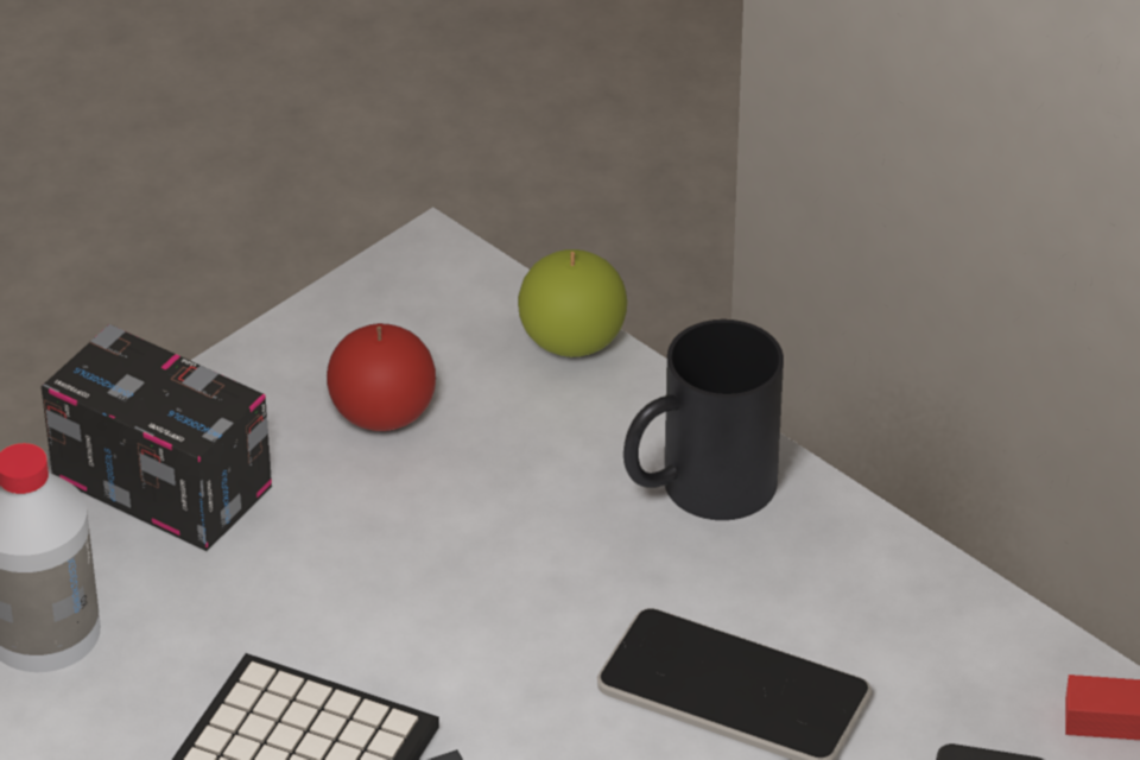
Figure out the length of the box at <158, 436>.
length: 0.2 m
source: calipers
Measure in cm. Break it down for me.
Real size = 20.0 cm (as stated)
No estimate is needed, so the answer is 20.0 cm.
